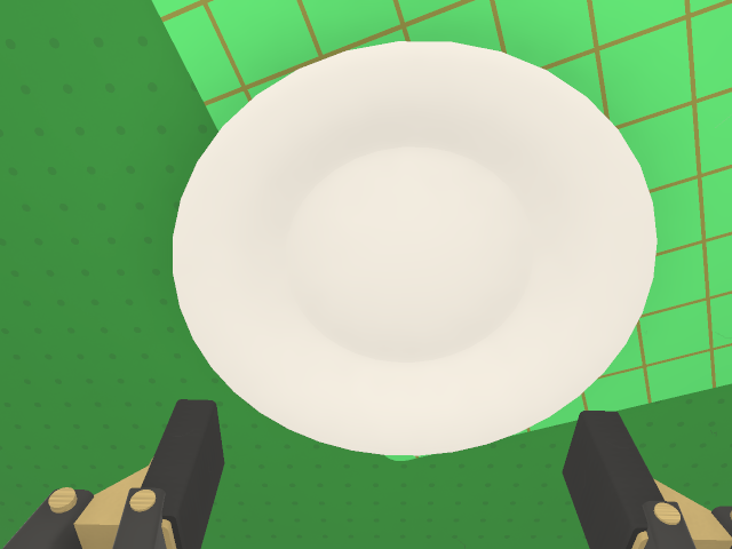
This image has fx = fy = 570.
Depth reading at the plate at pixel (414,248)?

It's roughly 21.2 cm from the lens.

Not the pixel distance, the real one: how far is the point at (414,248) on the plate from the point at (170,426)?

Close to 11.5 cm.

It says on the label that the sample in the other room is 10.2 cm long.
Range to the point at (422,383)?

Approximately 24.1 cm.

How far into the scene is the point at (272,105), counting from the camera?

Roughly 16.8 cm from the viewpoint.

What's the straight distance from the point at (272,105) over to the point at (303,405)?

approx 12.5 cm

